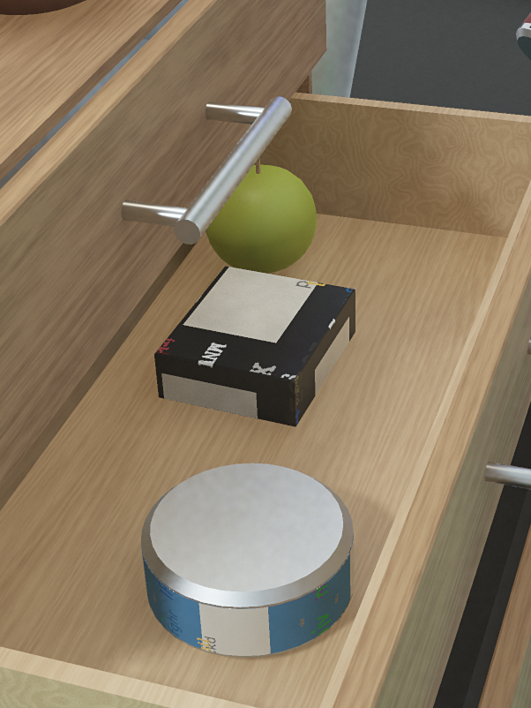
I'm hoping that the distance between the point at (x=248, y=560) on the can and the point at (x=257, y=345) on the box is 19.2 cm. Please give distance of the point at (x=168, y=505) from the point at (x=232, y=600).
6 cm

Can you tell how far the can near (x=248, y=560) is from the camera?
56.1 cm

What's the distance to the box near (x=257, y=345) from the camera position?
69.6 cm

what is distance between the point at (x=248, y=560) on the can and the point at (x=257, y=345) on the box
15.9 cm

